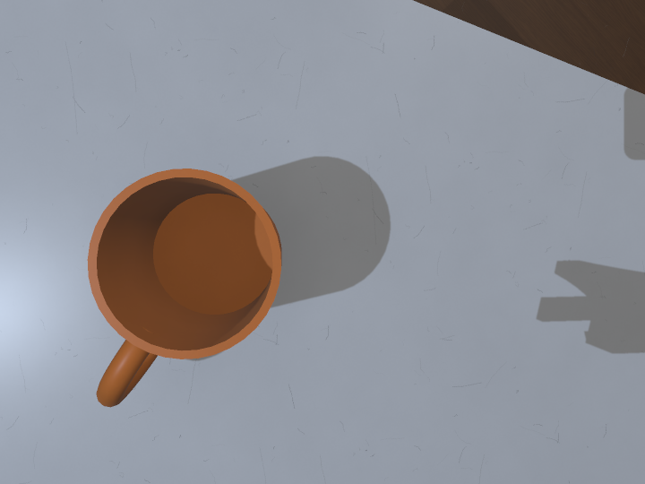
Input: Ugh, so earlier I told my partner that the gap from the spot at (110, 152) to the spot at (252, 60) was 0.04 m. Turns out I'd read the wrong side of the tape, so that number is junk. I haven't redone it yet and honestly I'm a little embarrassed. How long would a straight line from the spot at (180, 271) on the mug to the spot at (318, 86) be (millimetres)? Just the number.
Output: 115
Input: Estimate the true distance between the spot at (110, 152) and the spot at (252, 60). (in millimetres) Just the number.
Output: 84
